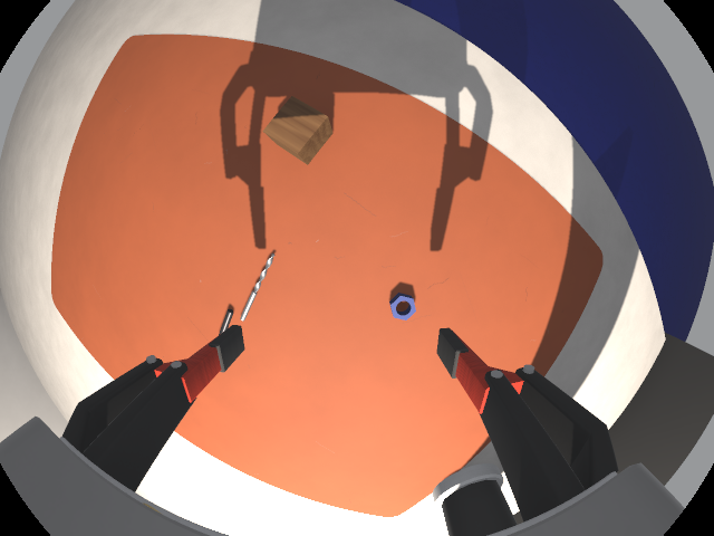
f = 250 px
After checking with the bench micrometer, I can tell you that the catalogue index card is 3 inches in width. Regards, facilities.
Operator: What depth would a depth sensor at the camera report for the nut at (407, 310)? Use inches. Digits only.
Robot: 7
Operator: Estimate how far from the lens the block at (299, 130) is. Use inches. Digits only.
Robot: 5
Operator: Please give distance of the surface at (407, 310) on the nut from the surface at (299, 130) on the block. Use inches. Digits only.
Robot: 5
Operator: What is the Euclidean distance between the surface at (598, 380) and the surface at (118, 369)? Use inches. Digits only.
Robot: 24
